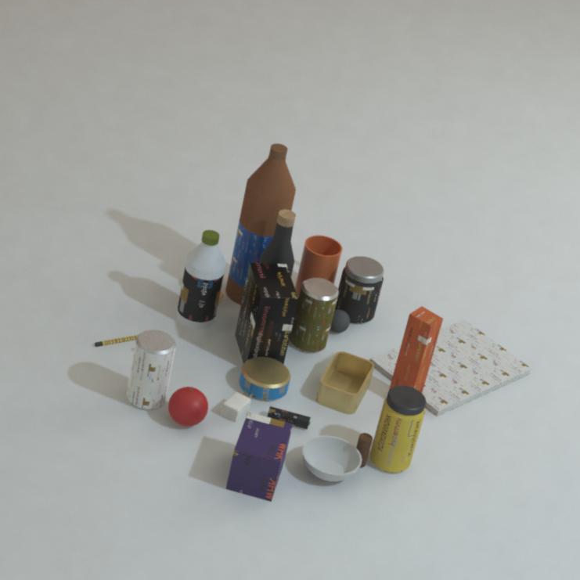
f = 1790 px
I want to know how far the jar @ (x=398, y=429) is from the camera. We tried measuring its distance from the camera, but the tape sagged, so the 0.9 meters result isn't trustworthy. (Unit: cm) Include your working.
True span ≈ 6.6 cm
Edge pixels: (378, 423), (418, 434)
Span in pixels = √((418 − 378)² + (434 − 423)²) = 41 px
Depth = focal length × true span / span in pixels = 1790 × 6.6 / 41 = 288.1 cm
